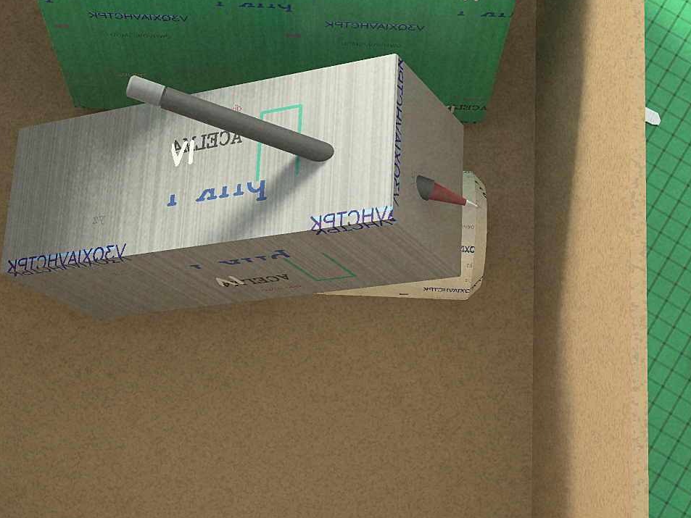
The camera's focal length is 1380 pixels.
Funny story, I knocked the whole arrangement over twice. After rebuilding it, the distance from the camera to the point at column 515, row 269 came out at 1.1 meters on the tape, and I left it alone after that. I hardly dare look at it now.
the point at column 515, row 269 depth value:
1.1 meters
